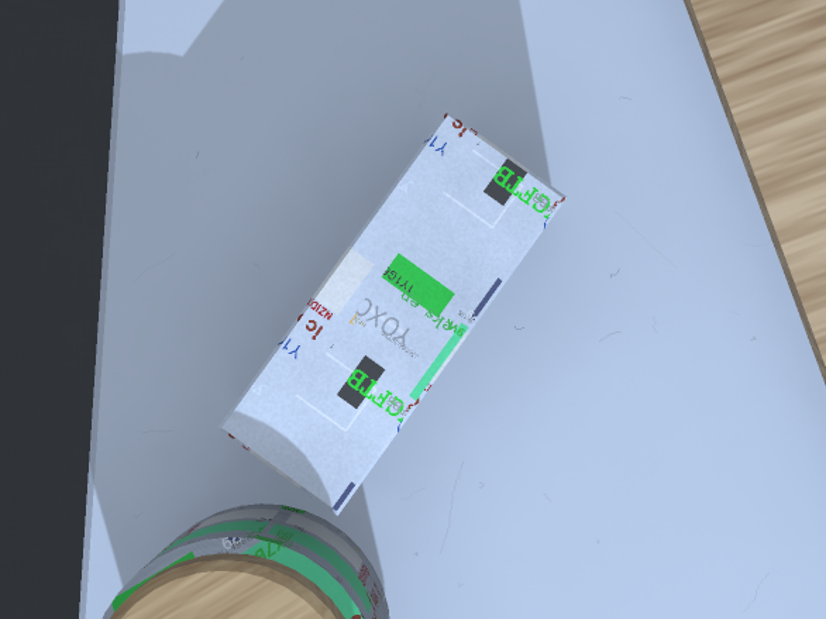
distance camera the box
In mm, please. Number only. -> 467
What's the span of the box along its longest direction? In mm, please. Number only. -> 87
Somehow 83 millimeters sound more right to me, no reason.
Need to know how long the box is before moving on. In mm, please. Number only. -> 87
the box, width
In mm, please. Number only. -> 33
